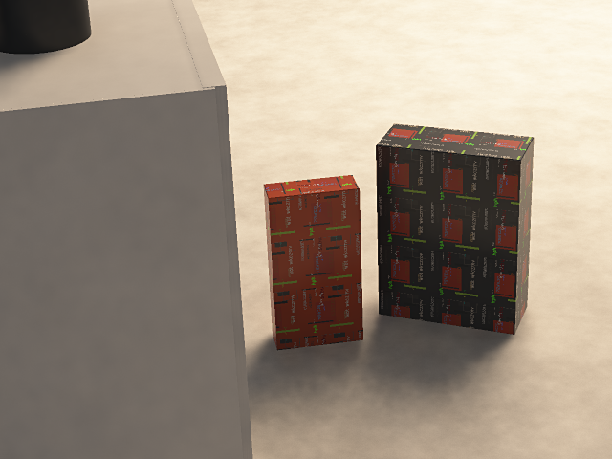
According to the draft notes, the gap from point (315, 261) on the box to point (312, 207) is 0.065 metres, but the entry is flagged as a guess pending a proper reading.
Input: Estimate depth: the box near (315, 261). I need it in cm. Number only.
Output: 138.4
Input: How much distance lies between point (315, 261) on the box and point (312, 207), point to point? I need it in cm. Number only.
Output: 6.3
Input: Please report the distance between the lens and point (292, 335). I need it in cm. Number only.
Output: 141.9
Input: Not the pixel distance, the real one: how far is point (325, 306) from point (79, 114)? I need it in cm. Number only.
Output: 58.2
